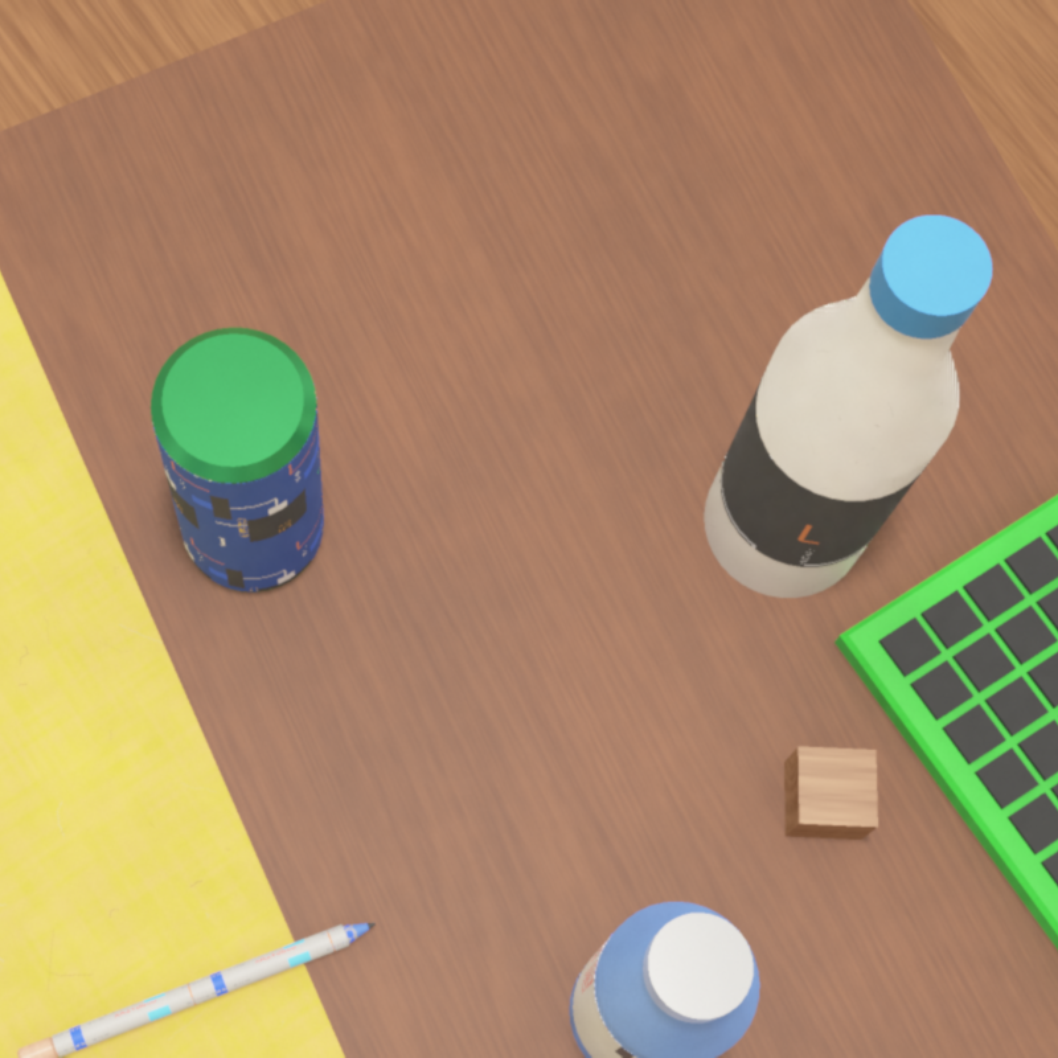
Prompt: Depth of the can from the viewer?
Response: The depth is 691 millimetres.

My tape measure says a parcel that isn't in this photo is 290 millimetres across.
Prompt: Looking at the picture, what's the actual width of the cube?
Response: 31 millimetres or so.

